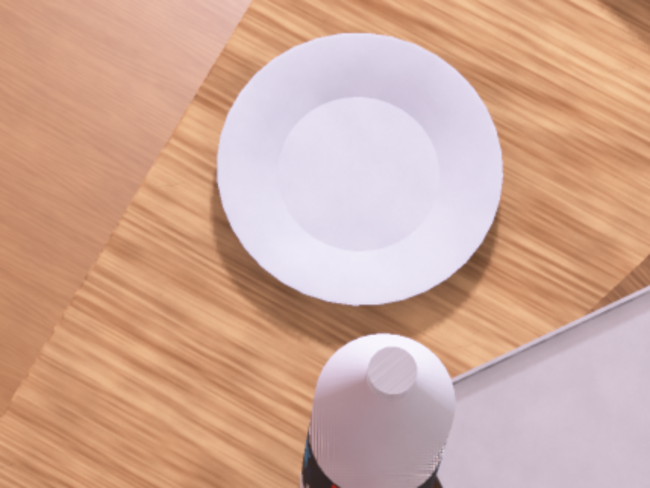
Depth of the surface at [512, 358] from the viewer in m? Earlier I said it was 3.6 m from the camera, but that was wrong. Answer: 2.75 m
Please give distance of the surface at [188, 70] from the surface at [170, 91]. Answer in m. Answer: 0.03 m
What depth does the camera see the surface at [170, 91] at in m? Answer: 3.8 m
